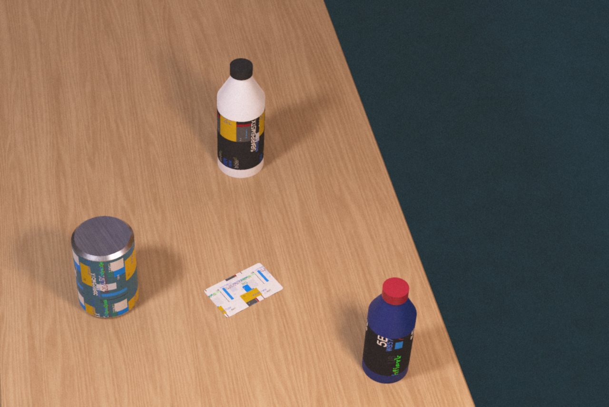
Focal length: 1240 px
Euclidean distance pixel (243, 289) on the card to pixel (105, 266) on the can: 0.19 meters
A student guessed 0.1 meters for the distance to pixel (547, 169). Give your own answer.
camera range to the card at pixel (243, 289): 1.56 meters
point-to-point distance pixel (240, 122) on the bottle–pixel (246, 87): 0.05 meters
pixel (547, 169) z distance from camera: 3 meters
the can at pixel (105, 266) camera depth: 1.45 meters
